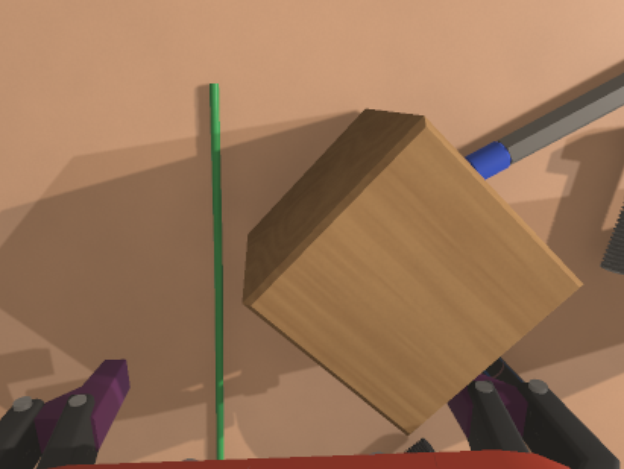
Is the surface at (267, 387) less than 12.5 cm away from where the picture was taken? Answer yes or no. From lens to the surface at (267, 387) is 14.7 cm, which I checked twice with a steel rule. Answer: no
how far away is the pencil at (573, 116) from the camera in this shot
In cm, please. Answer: approx. 12.3 cm
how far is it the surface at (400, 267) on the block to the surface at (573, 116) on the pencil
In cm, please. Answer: approx. 7.4 cm
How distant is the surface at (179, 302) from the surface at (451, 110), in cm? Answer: approx. 9.6 cm
